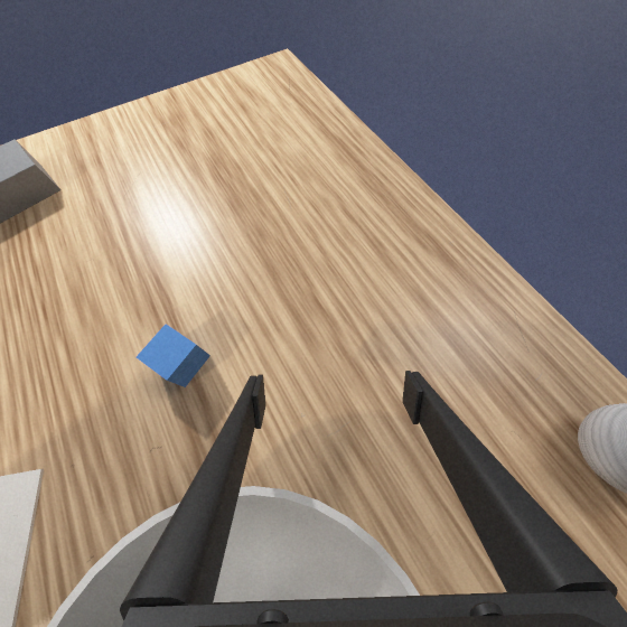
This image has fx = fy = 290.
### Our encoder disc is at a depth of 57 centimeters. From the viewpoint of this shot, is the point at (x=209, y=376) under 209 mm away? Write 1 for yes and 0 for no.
1

